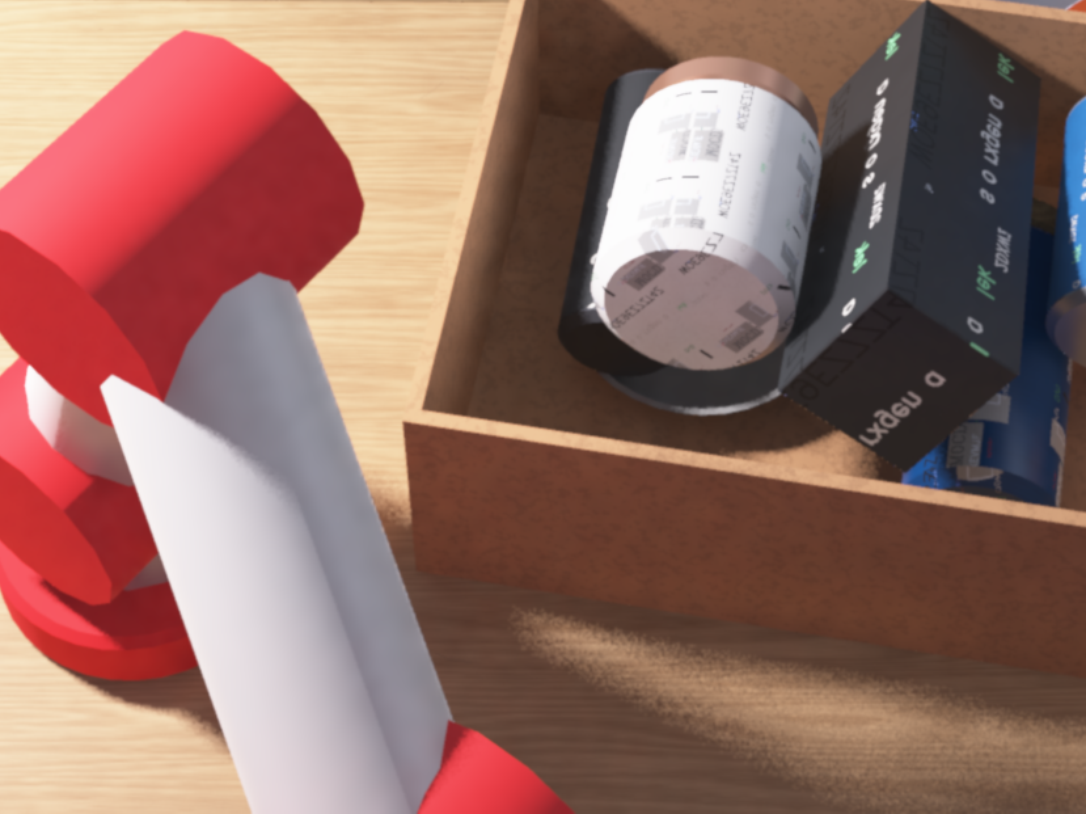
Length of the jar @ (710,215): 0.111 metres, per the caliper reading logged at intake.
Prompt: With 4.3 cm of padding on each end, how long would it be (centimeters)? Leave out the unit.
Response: 19.7

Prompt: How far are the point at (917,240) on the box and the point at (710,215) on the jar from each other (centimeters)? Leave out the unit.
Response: 6.9

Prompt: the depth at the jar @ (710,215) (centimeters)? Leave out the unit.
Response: 89.9

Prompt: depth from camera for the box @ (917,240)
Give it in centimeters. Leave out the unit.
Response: 89.8

